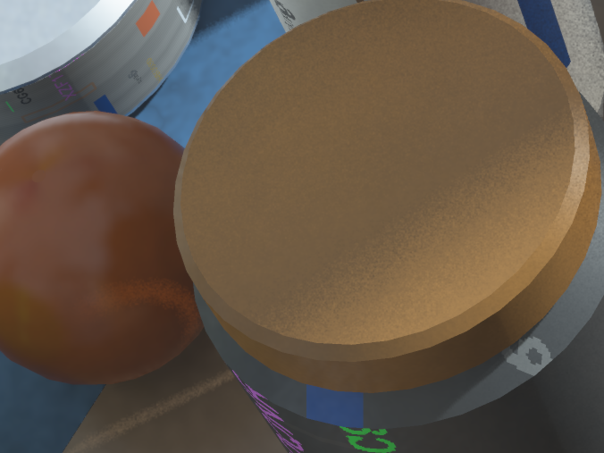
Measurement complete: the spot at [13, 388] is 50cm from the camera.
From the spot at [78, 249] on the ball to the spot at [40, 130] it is 3.2cm.
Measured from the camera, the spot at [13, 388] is 50cm away.
